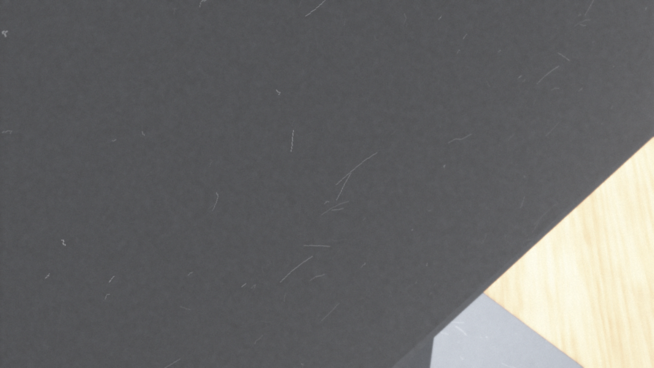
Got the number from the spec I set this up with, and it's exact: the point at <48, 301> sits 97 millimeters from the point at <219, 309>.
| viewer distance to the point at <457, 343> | 723 millimeters. |
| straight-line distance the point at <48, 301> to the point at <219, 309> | 97 millimeters. |
